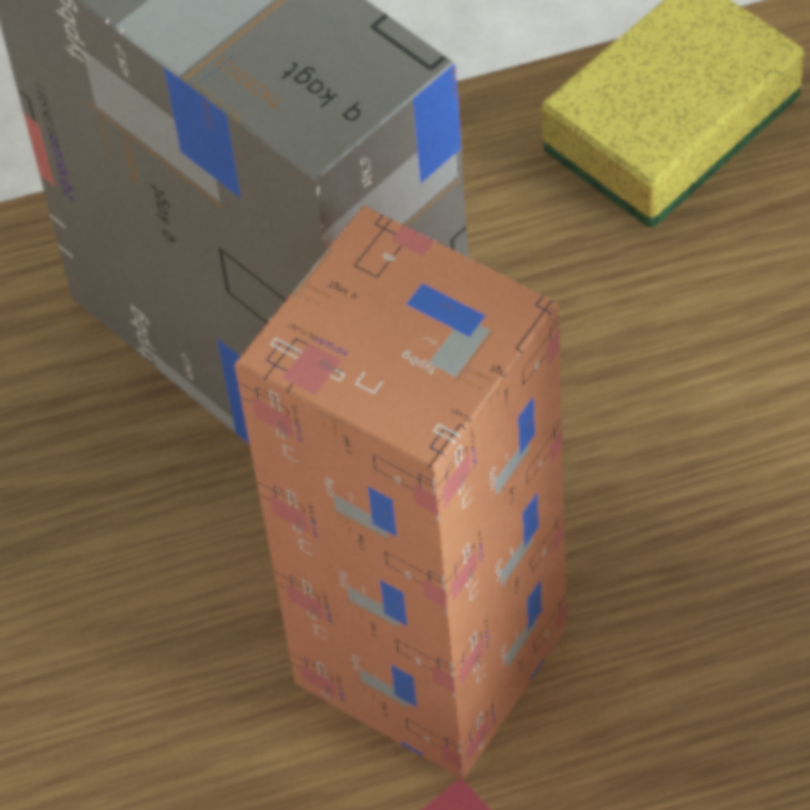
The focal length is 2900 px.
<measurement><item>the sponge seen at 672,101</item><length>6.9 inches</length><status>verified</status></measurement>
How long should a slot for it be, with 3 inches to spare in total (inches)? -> 9.9 inches
